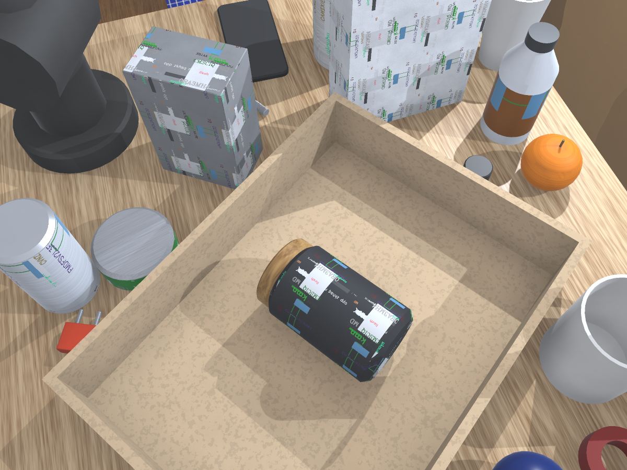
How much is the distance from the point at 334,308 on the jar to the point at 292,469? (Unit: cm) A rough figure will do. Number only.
15
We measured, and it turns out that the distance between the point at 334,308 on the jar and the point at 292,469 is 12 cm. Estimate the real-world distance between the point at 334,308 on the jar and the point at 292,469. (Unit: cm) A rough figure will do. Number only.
12
